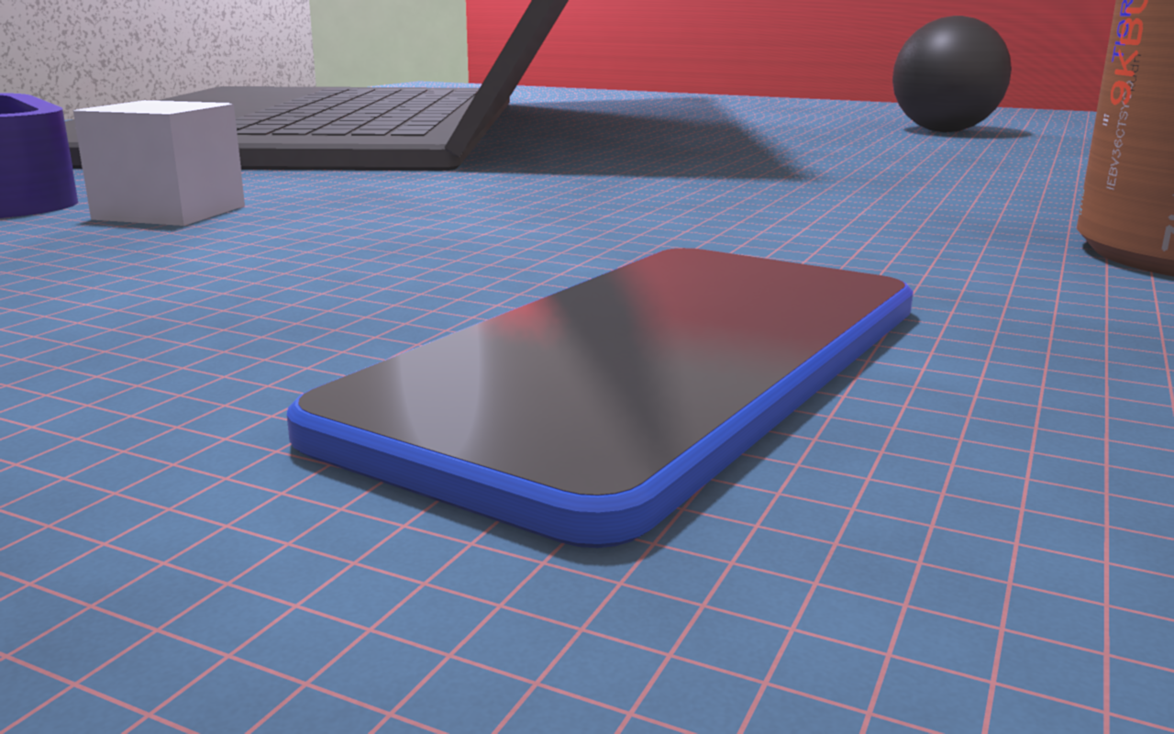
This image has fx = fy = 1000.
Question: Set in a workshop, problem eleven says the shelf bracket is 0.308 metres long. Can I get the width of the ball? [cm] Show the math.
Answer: Depth ≈ 58.2 cm
Opposite edges: (893, 73), (1010, 73)
Size in pixels = 1010 - 893 = 117 px
True size = depth × size in pixels / focal length = 58.2 × 117 / 1000 = 6.8 cm
